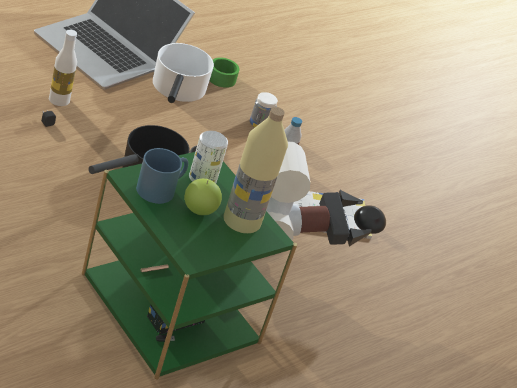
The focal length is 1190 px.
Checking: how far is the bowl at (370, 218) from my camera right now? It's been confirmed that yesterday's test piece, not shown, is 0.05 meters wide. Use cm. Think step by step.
Actual size ≈ 8.3 cm
Edges: (355, 212), (385, 224)
Apparent size = √((385 − 355)² + (224 − 212)²) = 32 px
Distance from the camera = focal length × actual size / apparent size = 1190 × 8.3 / 32 = 308.7 cm
